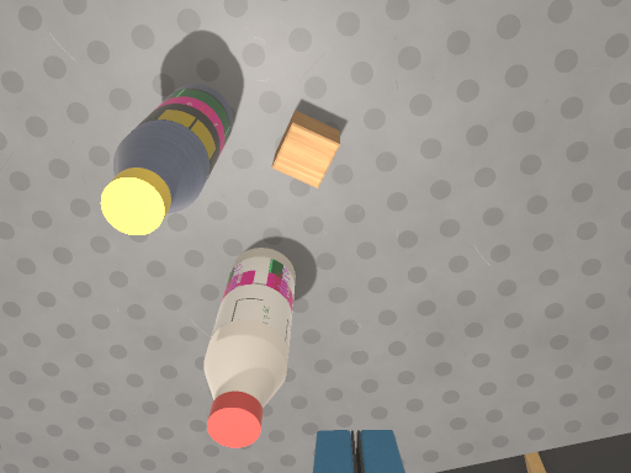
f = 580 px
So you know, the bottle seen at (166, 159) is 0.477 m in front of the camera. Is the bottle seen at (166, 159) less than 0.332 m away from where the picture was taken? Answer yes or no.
No
